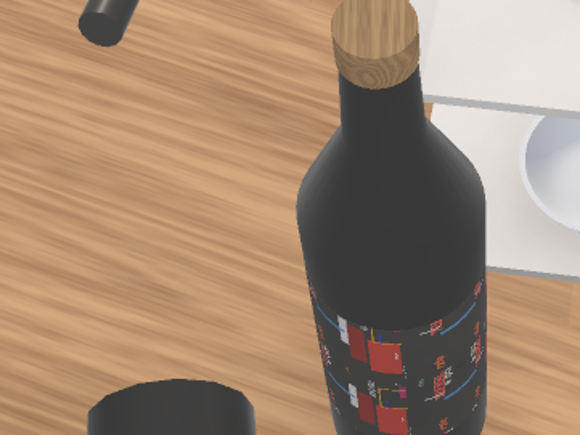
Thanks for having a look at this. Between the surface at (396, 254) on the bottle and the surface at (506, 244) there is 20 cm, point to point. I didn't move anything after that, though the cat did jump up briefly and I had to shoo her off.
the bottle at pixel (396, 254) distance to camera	57 cm.
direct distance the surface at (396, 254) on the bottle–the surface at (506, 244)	20 cm.
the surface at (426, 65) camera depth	66 cm.
